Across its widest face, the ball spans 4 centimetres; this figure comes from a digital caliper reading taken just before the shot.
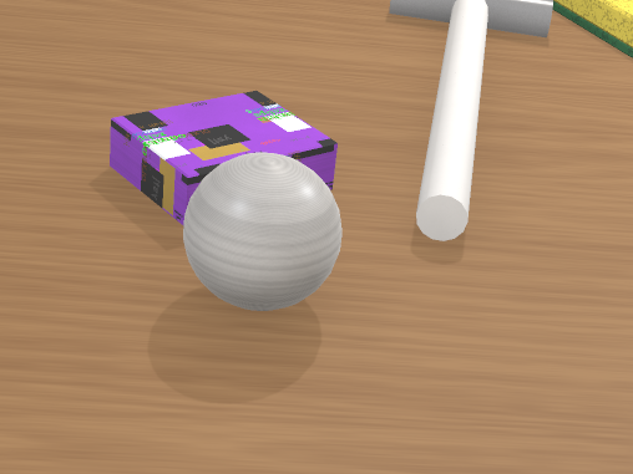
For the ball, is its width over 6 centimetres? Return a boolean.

false

